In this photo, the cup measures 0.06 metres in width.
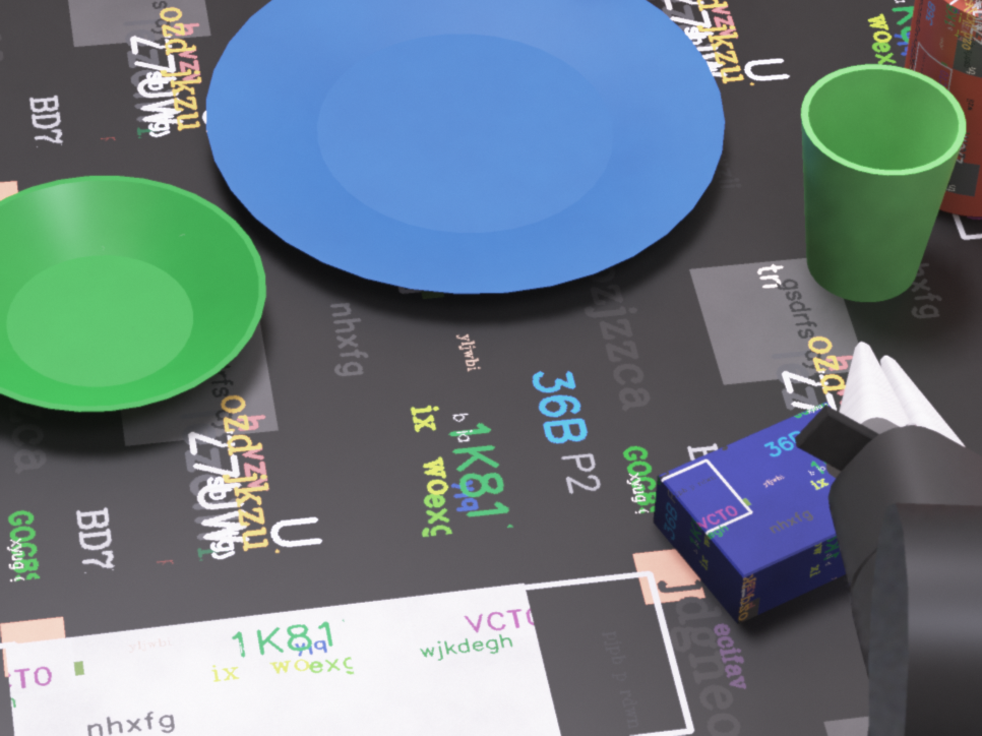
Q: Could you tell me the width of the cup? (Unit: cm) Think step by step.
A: Real size = 6.0 cm, as given
There's nothing to calculate: the width is 6.0 cm.
